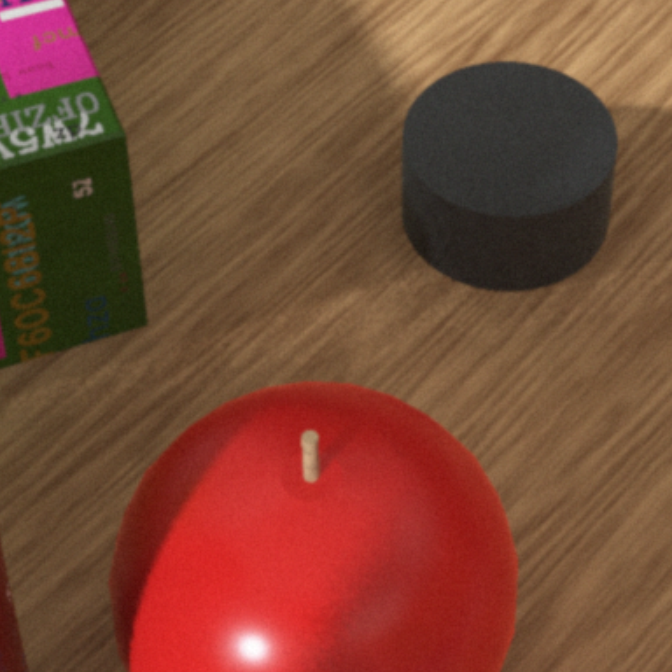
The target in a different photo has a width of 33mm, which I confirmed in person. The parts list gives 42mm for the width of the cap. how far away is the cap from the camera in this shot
455mm
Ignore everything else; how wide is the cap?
42mm
